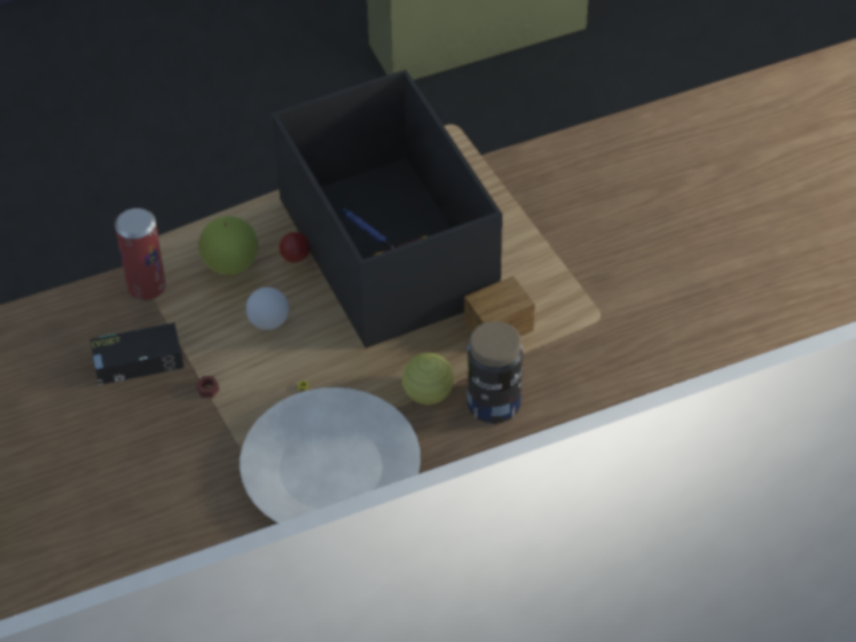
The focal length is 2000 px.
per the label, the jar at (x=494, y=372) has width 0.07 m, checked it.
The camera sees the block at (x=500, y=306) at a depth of 2.74 m.
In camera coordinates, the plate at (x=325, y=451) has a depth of 2.65 m.
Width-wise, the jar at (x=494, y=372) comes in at 0.07 m.
